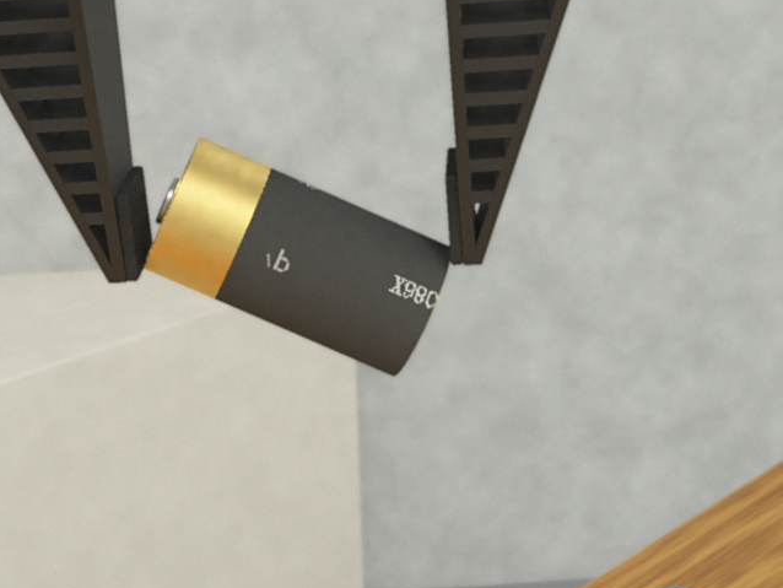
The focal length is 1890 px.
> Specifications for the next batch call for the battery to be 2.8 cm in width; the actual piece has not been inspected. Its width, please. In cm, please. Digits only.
2.5
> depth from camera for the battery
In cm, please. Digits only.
33
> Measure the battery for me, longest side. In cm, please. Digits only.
5.1
